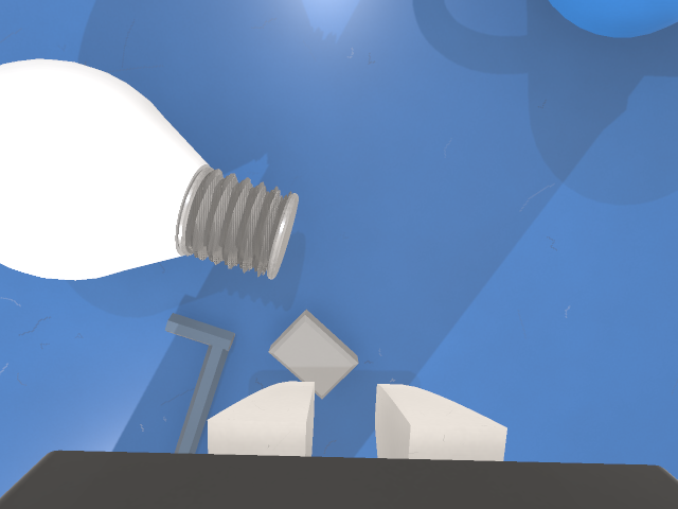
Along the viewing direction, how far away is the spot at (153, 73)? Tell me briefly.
132 mm or so.

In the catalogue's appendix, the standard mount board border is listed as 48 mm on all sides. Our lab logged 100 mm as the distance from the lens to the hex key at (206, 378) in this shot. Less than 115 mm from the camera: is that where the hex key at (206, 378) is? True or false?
true

